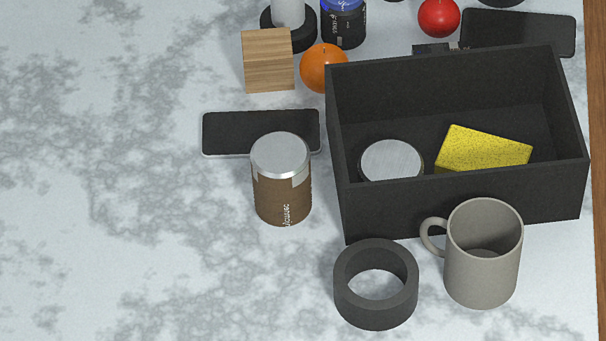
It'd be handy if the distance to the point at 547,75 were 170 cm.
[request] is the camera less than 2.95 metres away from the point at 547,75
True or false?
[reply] true
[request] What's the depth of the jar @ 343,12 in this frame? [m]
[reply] approx. 2.01 metres
